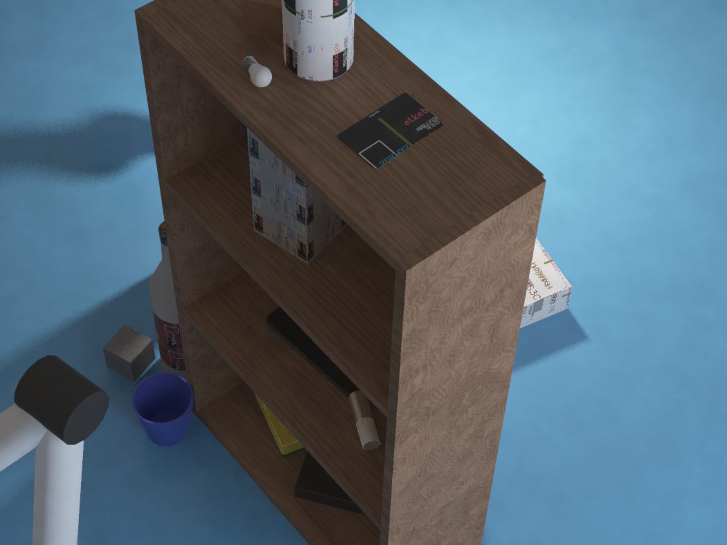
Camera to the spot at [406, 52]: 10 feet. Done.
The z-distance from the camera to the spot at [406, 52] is 10 feet.
